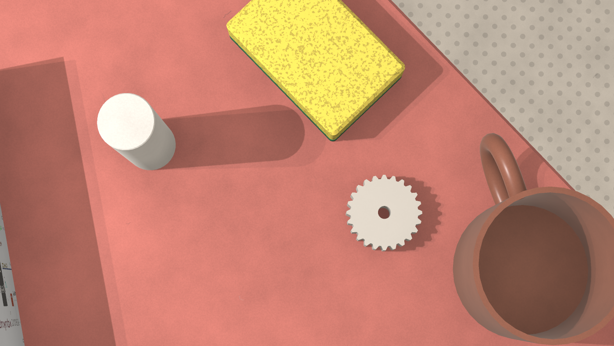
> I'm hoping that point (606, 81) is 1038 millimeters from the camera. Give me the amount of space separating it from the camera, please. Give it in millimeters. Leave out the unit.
1303
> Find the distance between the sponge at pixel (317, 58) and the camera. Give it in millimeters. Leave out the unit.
618
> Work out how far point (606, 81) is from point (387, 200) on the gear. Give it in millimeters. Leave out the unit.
759
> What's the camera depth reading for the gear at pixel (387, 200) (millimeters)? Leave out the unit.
622
